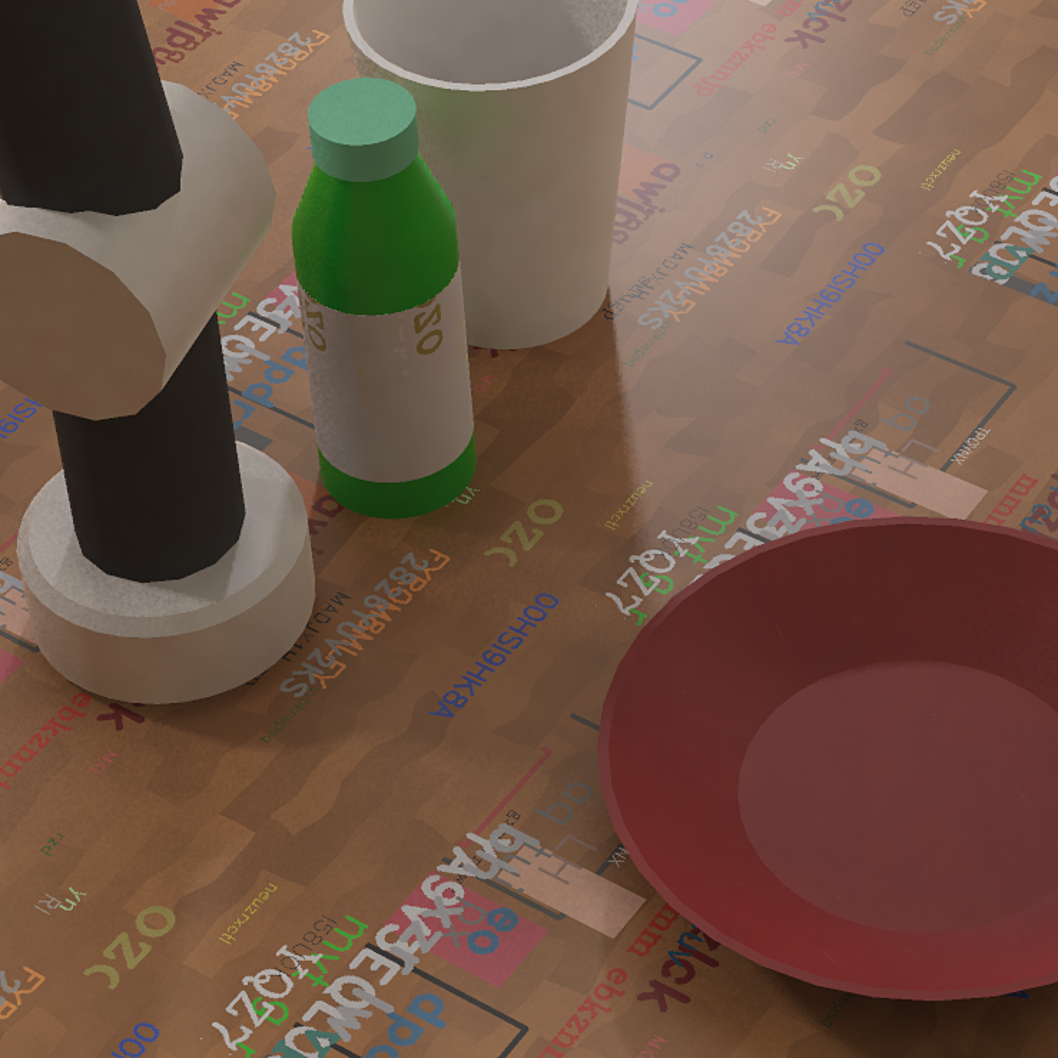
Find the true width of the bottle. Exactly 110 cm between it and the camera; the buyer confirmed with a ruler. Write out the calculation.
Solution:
Distance = 110.0 cm (as stated)
Edges: (299, 305), (461, 290)
Size in pixels = sqrt((461 - 299)**2 + (305 - 290)**2) = 163 px
Focal length ~ 3710 px
Physical size = distance * size in pixels / focal length = 110.0 * 163 / 3710 = 4.8 cm
